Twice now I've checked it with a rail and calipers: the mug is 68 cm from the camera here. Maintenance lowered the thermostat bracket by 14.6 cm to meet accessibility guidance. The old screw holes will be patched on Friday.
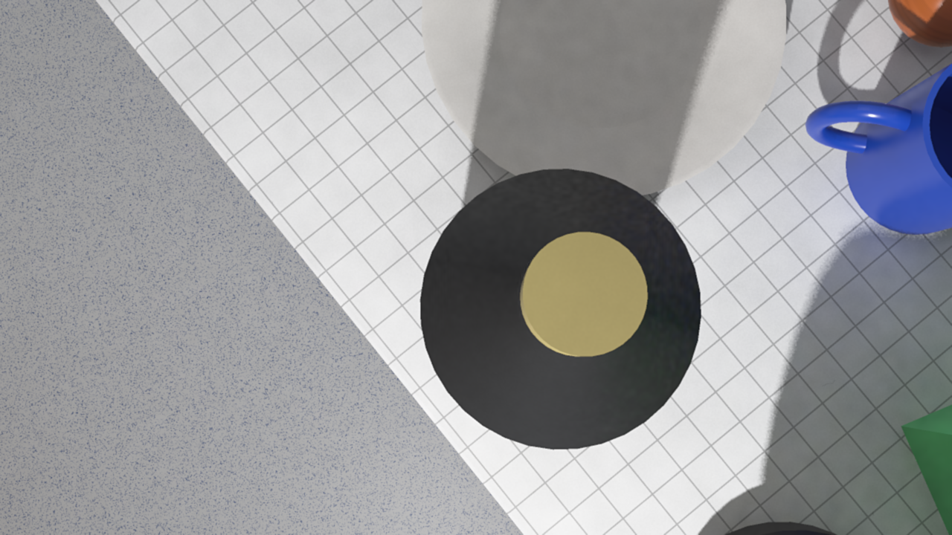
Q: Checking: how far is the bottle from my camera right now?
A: approx. 35 cm
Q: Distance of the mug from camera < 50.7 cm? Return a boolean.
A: false
